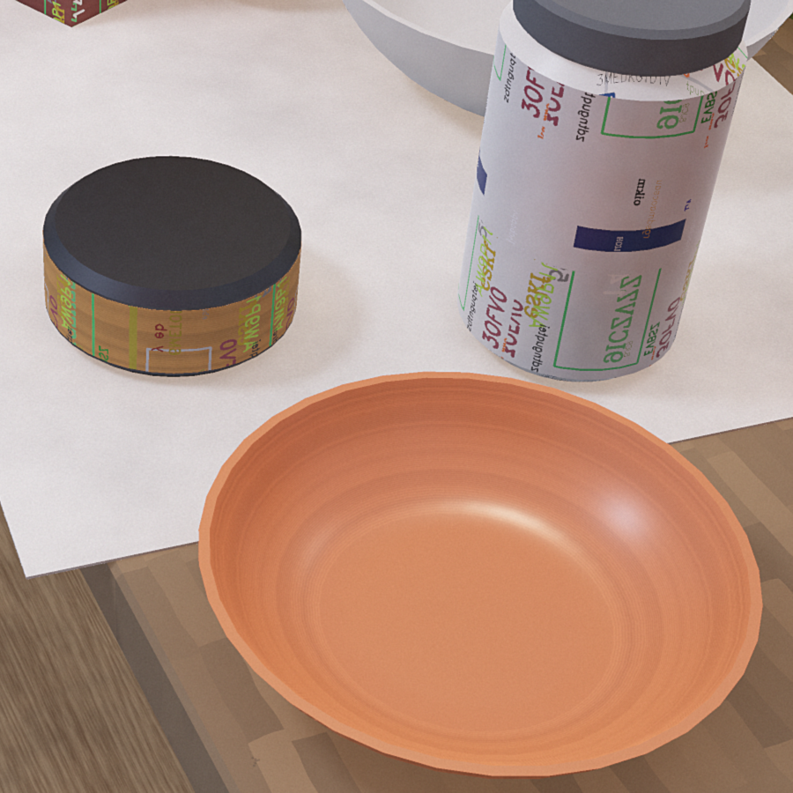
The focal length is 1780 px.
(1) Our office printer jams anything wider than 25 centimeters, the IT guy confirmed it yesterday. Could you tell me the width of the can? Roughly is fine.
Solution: 8 centimeters
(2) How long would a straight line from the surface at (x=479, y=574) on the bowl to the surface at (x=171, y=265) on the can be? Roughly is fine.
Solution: 14 centimeters
